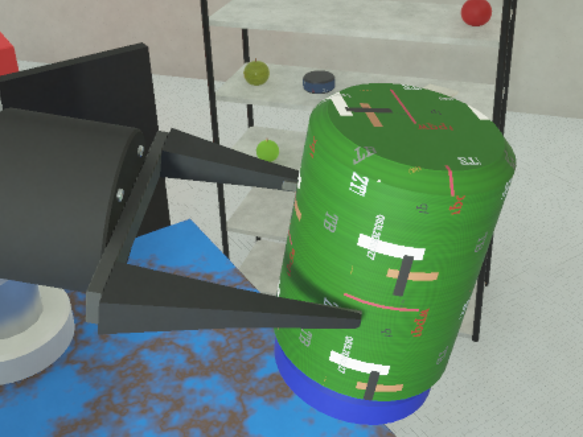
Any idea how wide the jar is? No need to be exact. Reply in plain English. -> 7 cm, roughly.
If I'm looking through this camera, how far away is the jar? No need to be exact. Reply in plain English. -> It's about 26 cm away.
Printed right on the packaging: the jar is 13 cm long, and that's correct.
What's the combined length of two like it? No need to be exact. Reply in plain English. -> That comes to 26 cm.
